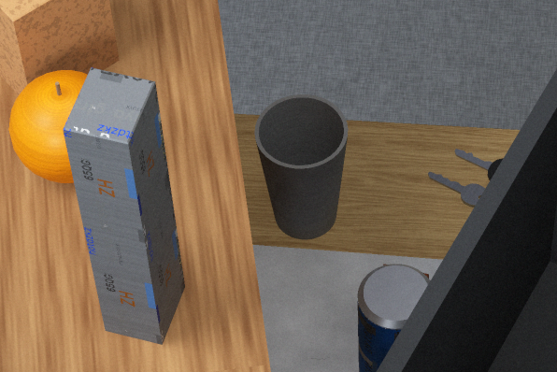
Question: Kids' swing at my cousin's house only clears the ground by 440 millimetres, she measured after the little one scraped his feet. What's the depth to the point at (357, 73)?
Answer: approximately 2537 millimetres

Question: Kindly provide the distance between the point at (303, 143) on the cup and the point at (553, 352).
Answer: approximately 249 millimetres

